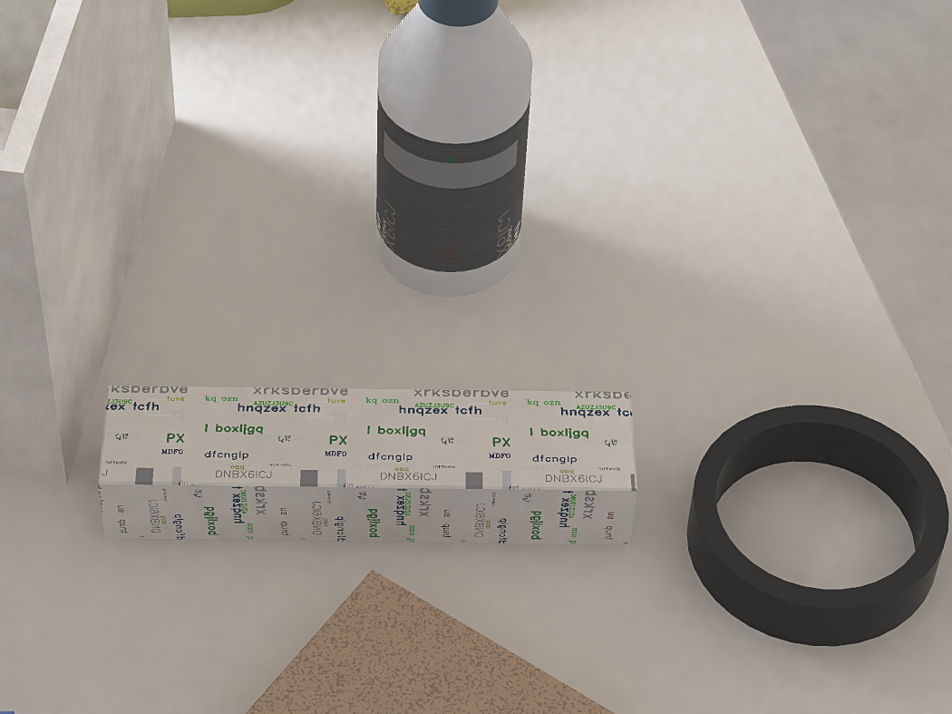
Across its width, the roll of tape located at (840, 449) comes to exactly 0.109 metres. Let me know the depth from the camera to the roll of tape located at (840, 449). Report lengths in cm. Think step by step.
Real size ≈ 10.9 cm, as given
Edges: (693, 491), (939, 559)
Size in pixels = √((939 − 693)² + (559 − 491)²) = 255 px
Focal length ≈ 2580 px
Distance from the camera = focal length × real size ÷ size in pixels = 2580 × 10.9 ÷ 255 = 110.3 cm
